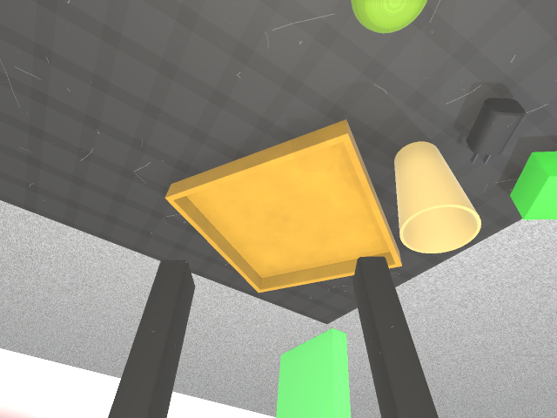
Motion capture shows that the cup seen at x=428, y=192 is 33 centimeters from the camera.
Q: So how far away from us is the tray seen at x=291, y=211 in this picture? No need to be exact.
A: The tray seen at x=291, y=211 has a depth from the camera of 50 centimeters.
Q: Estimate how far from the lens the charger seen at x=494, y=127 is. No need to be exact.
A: Relative to the camera, the charger seen at x=494, y=127 sits at a depth of 34 centimeters.
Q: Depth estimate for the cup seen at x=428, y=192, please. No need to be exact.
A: The distance from the camera to the cup seen at x=428, y=192 is 33 centimeters.
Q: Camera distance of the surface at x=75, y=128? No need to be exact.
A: Relative to the camera, the surface at x=75, y=128 sits at a depth of 43 centimeters.
